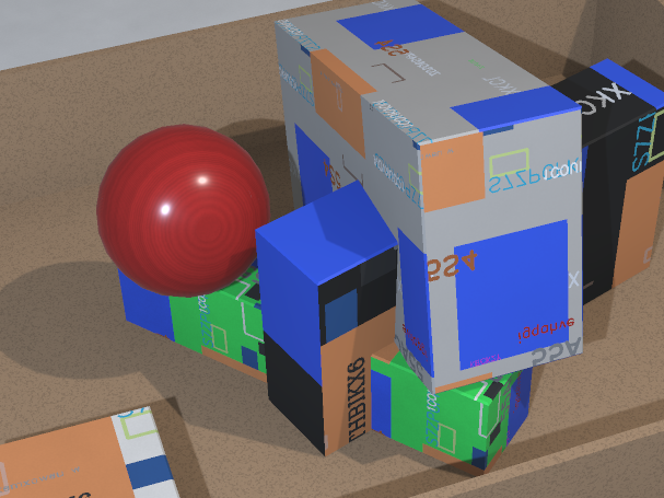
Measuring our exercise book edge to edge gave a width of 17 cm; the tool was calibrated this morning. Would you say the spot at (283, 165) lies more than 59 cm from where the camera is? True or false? True.
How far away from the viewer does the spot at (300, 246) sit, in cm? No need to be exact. 52
